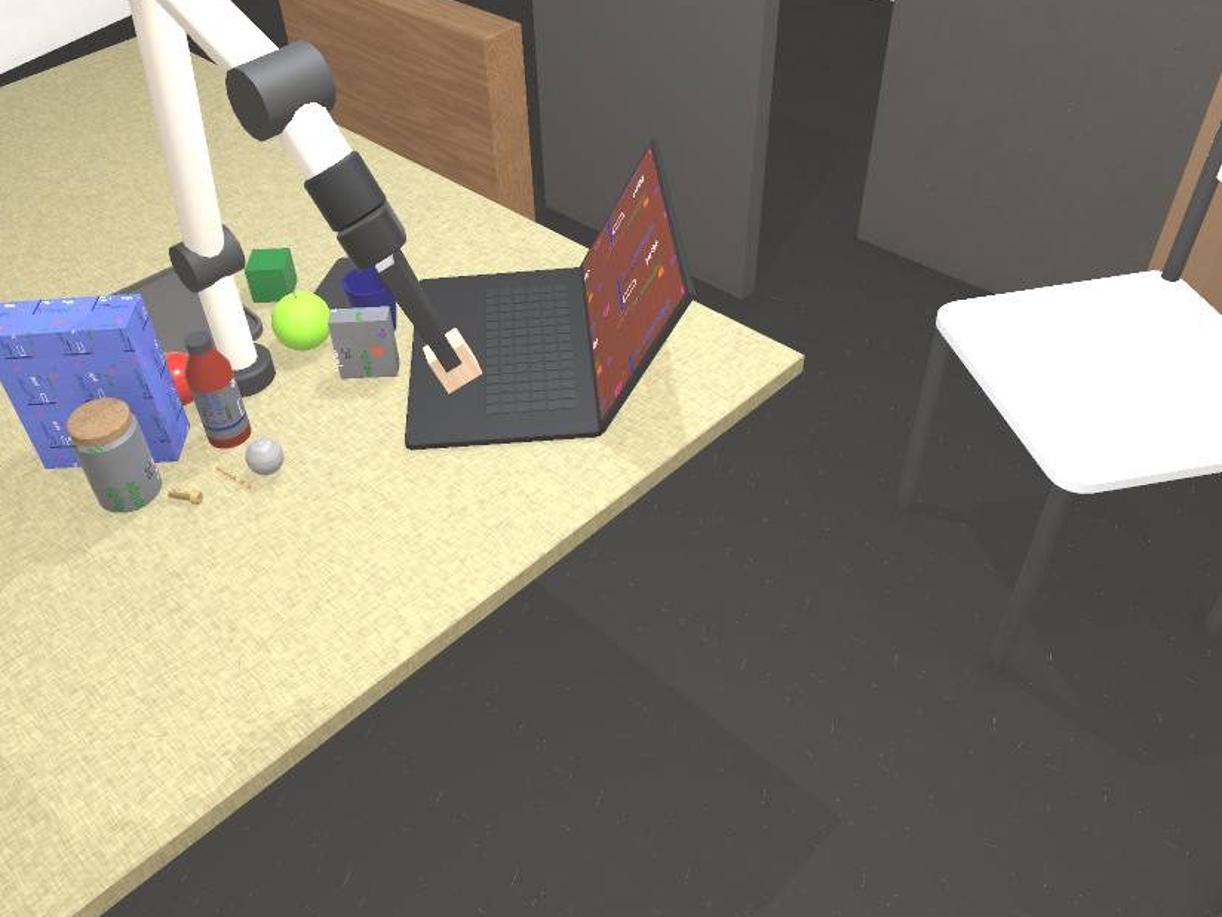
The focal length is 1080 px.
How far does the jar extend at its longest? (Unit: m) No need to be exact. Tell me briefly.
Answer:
It's about 0.13 metres long.
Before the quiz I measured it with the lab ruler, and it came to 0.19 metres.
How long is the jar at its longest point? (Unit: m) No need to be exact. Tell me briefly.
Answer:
According to the information above, 0.19 metres.
